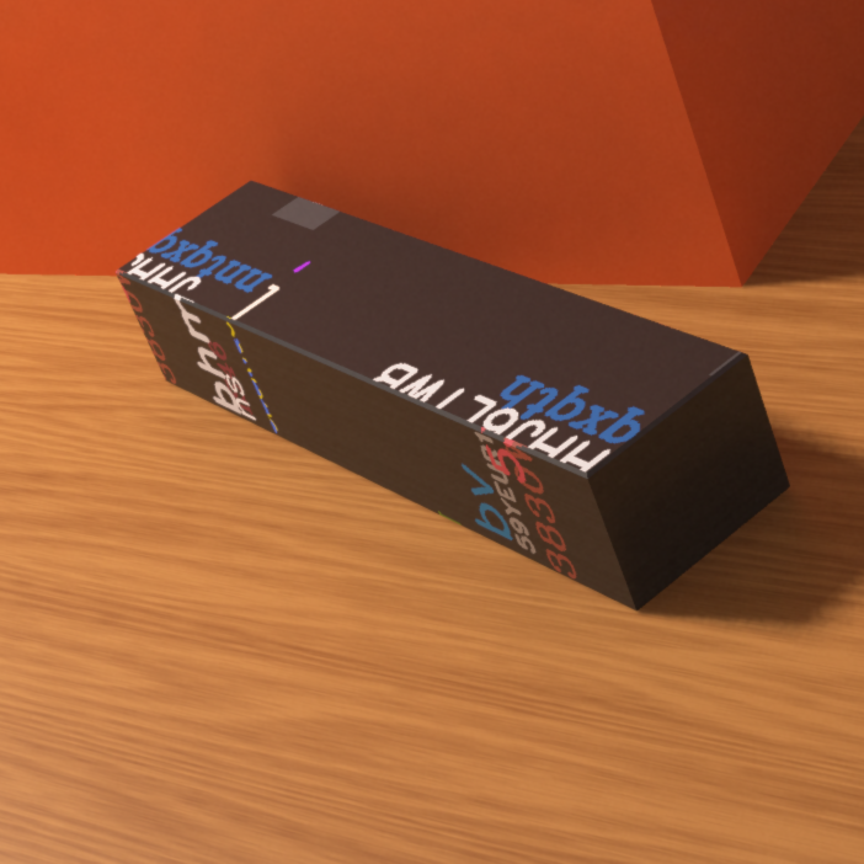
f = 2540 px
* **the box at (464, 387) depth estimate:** 55.2 cm
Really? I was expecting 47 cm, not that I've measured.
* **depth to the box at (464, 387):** 55.2 cm
